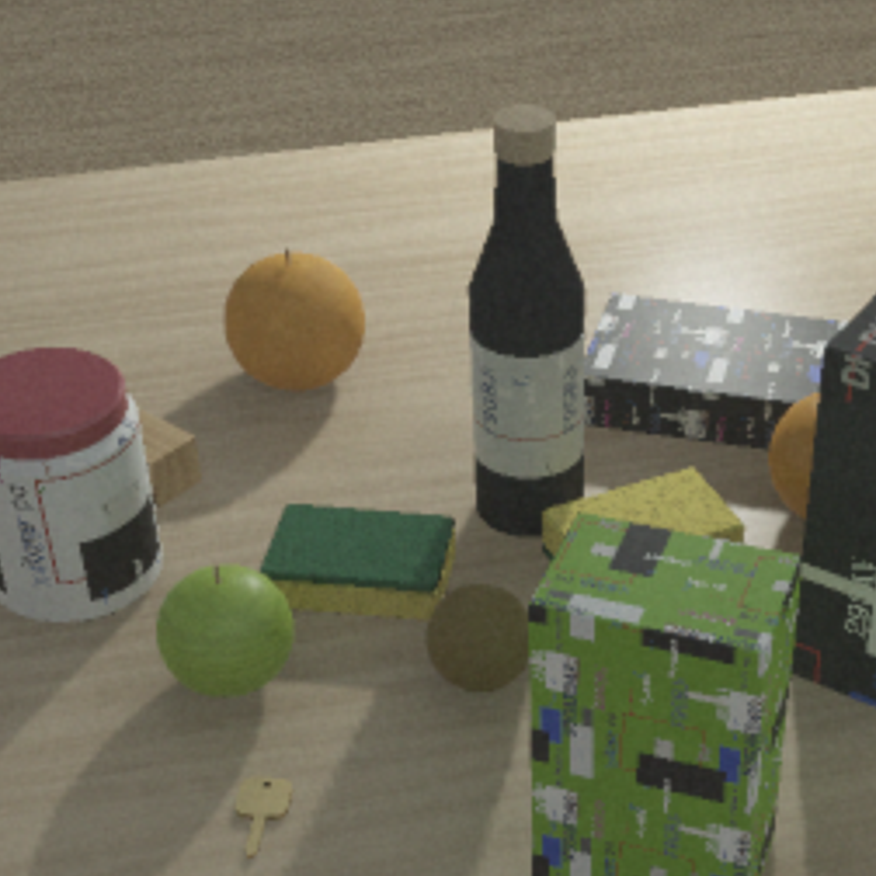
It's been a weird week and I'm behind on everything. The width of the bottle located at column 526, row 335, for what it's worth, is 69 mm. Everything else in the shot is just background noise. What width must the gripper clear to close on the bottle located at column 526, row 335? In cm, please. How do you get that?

Real size = 6.9 cm (given)
There's nothing to calculate: the width is 6.9 cm.
